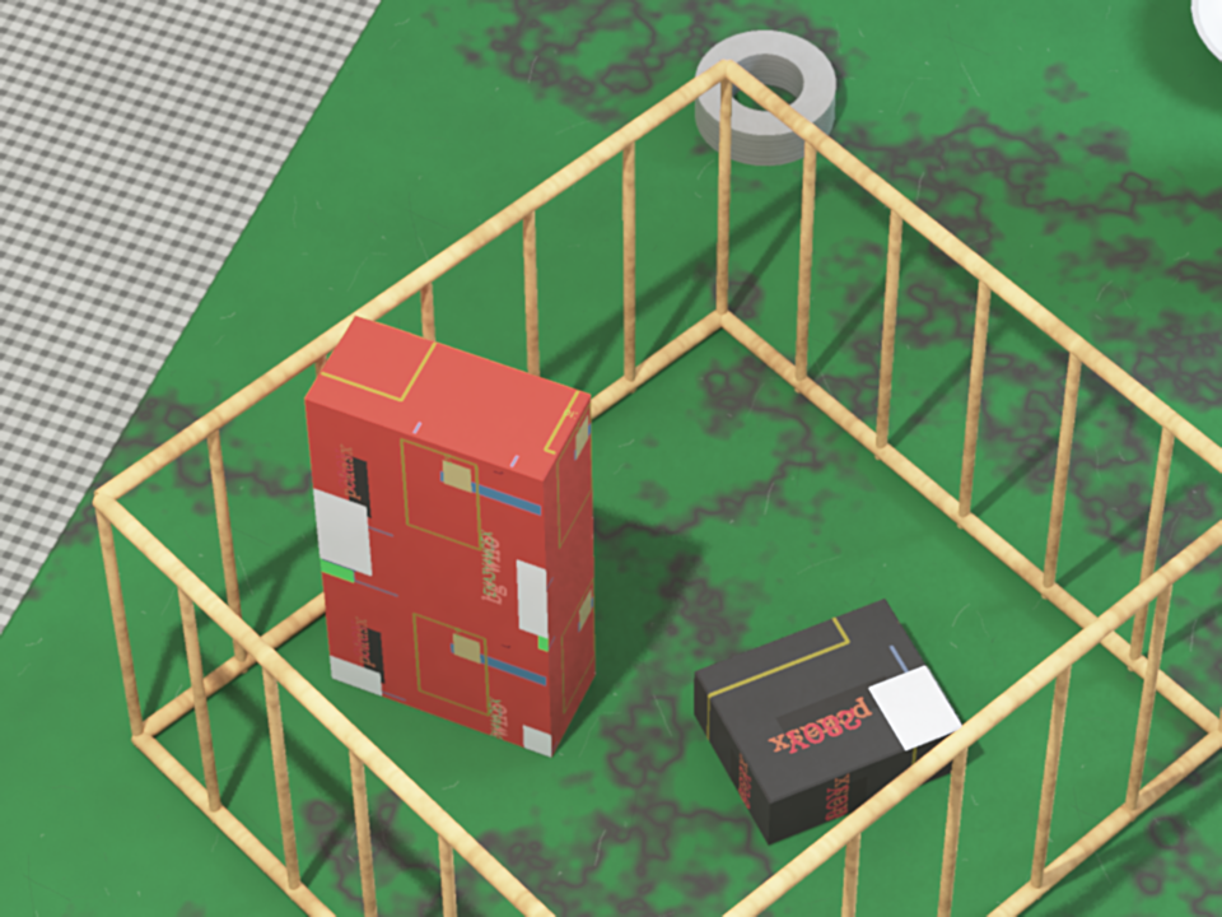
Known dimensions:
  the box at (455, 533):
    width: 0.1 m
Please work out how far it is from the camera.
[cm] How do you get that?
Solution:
True size = 10.0 cm (from the question)
Opposite edges: (318, 537), (592, 533)
Size in pixels = sqrt((592 - 318)**2 + (537 - 533)**2) = 274 px
Focal length ~ 4490 px
Depth = focal length * true size / size in pixels = 4490 * 10.0 / 274 = 163.9 cm
